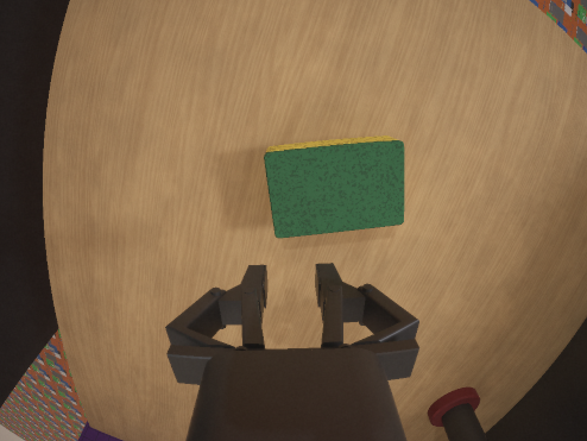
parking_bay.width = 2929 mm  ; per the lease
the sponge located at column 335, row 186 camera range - 219 mm
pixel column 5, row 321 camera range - 406 mm
